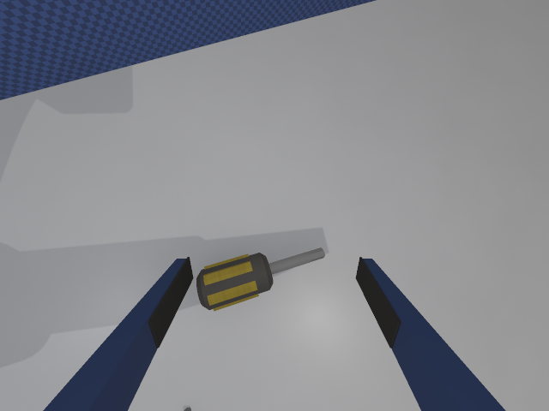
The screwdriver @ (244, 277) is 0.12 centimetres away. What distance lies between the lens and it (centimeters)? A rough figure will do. 0.12 centimetres can't be right. It looks like about 12 centimetres.
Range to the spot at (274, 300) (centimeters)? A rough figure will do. about 14 centimetres
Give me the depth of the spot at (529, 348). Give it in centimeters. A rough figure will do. about 17 centimetres
